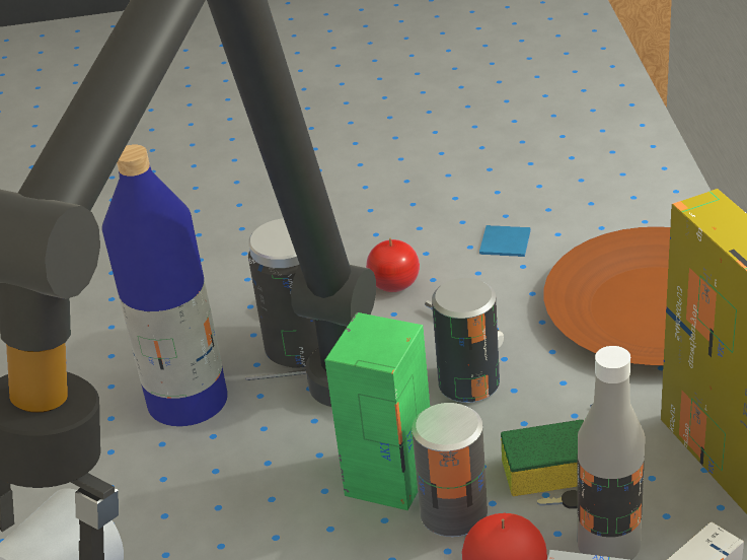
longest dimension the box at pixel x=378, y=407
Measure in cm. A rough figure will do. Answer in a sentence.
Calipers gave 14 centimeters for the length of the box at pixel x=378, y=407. It's 14 centimeters, as stated.
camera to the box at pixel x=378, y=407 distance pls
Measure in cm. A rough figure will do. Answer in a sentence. The camera is 101 centimeters from the box at pixel x=378, y=407.
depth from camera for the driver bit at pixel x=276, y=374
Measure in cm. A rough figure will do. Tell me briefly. Depth: 119 centimeters.
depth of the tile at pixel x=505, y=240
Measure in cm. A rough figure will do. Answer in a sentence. The depth is 131 centimeters.
